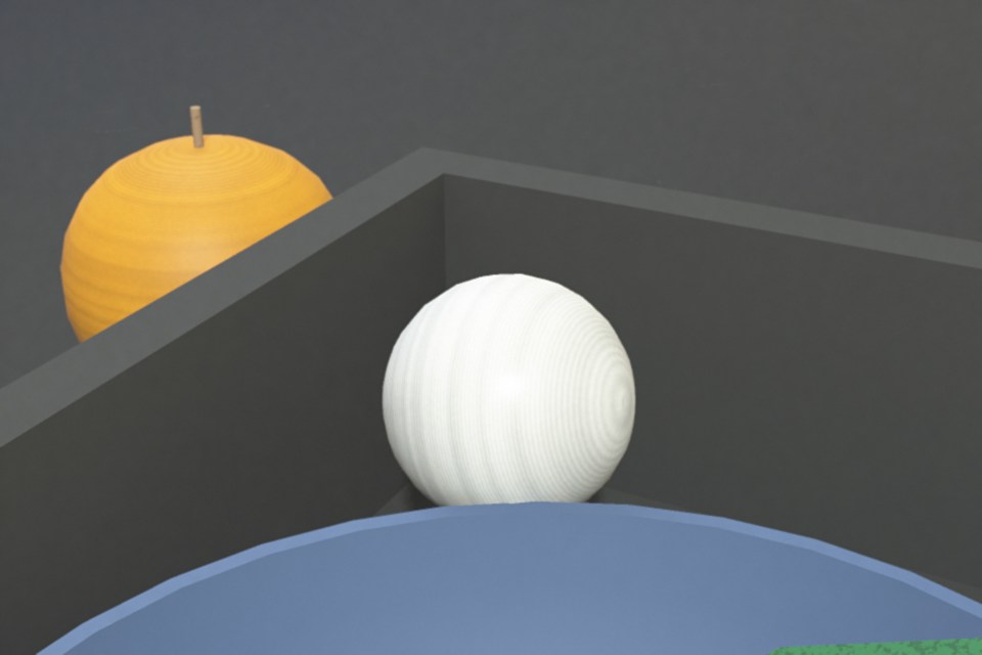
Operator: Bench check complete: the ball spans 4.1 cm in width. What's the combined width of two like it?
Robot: 8.2 cm
